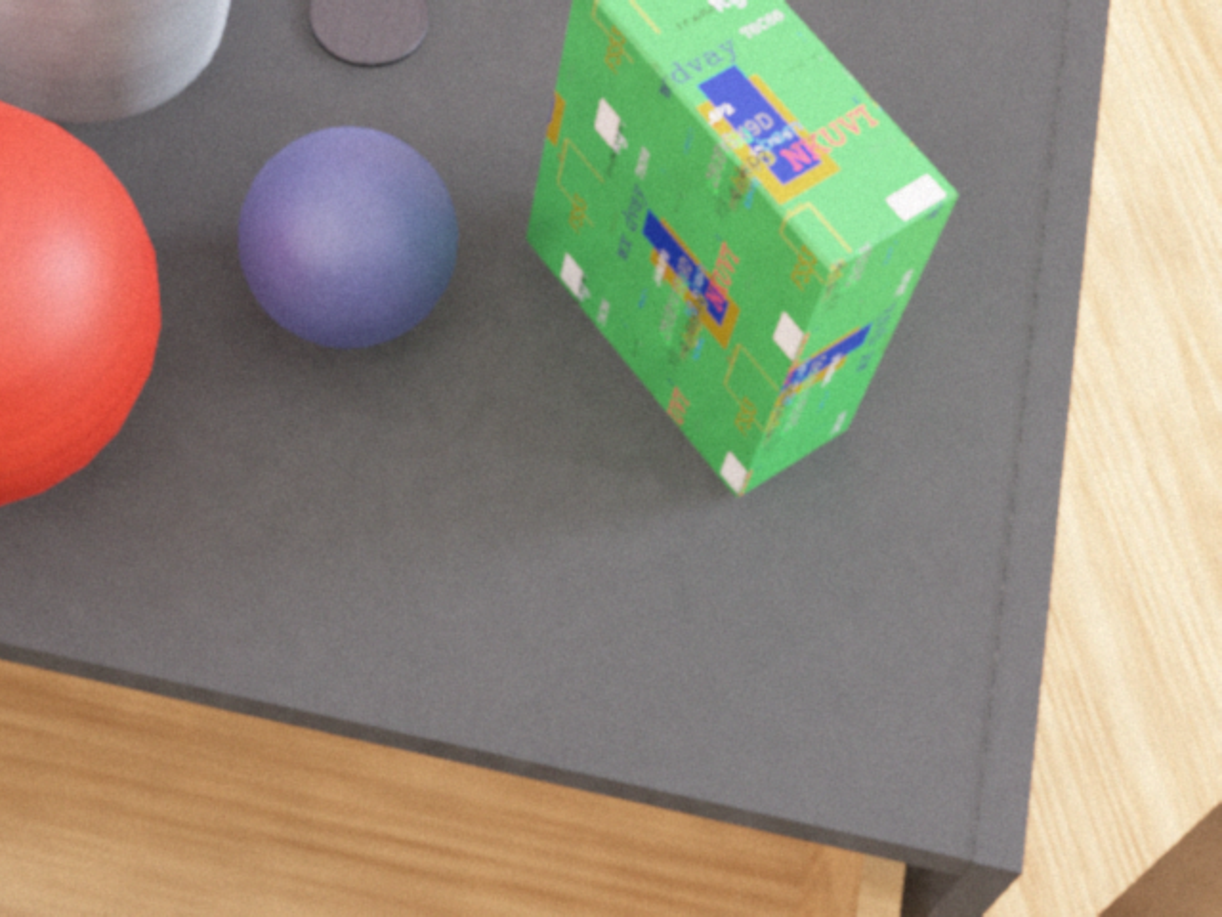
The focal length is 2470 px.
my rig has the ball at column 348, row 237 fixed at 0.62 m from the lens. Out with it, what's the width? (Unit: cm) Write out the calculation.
Depth = 62.0 cm, as given
Edges: (239, 236), (457, 236)
Size in the image = 457 - 239 = 218 px
True size = depth * size in the image / focal length = 62.0 * 218 / 2470 = 5.5 cm
